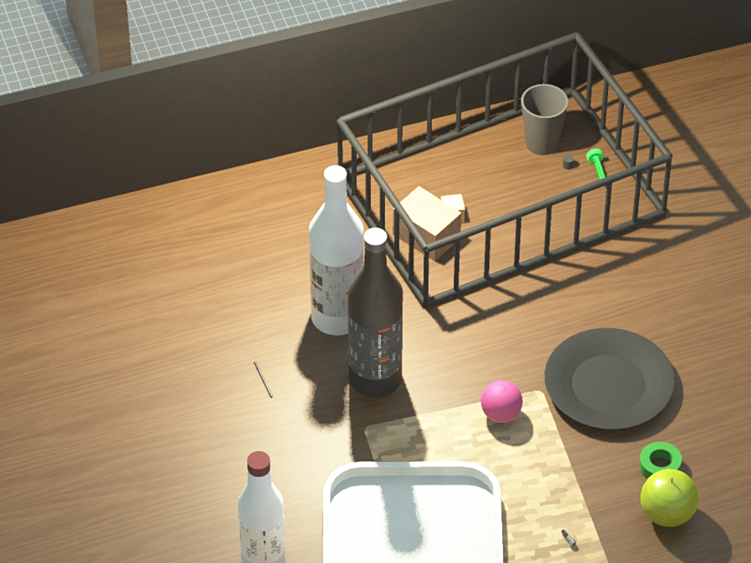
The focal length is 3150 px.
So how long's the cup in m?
It comes to about 0.11 metres.
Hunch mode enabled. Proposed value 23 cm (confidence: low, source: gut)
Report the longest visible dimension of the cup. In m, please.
Approximately 0.11 metres.
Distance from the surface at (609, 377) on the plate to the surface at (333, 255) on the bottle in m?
They're about 0.43 metres apart.
